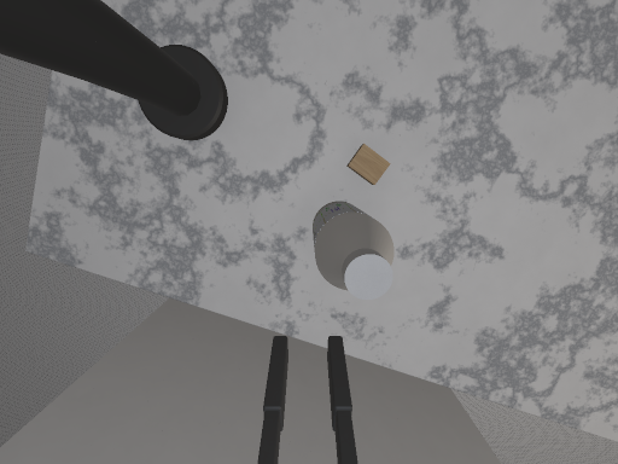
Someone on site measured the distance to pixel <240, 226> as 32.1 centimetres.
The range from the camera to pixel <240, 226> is 32.1 centimetres.
